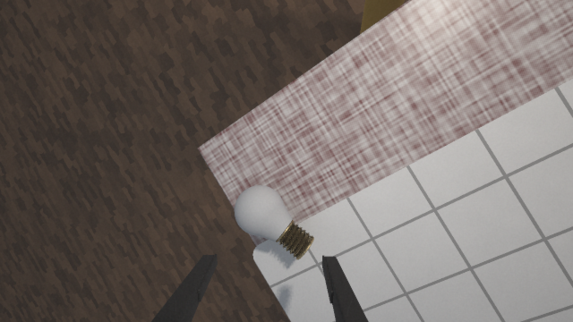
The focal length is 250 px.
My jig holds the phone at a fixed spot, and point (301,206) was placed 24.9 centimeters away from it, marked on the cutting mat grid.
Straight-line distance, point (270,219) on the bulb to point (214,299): 119.3 centimeters.
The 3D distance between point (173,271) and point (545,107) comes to 139.8 centimeters.
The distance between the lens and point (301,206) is 24.9 centimeters.
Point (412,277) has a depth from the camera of 23.3 centimeters.
